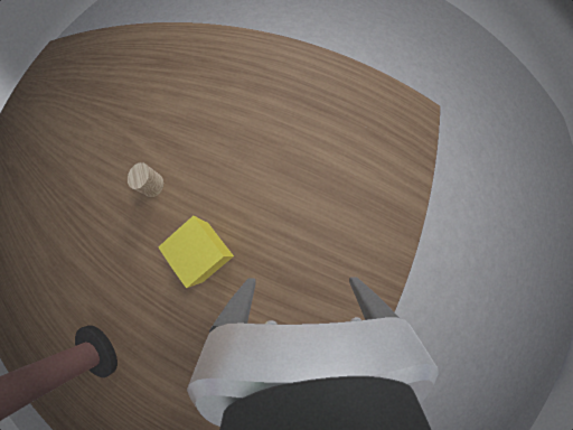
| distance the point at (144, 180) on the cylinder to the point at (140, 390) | 32.3 cm |
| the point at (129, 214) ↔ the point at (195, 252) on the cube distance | 15.2 cm |
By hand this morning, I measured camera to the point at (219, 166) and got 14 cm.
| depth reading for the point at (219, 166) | 14 cm |
